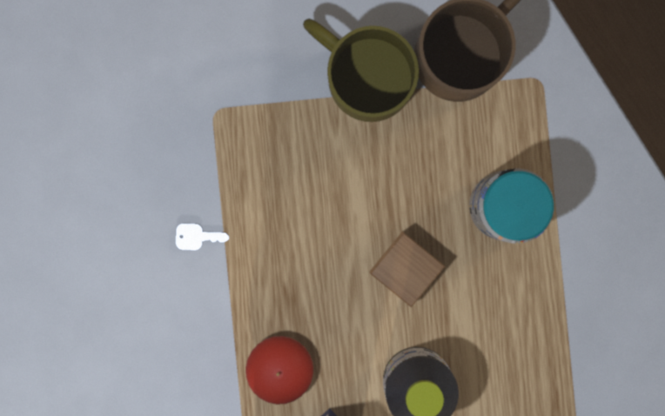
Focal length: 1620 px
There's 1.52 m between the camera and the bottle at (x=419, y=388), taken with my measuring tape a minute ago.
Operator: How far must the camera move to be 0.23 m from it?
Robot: 1.29 m.
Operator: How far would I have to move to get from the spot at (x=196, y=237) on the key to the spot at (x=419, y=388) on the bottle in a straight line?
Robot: Approx. 0.31 m.
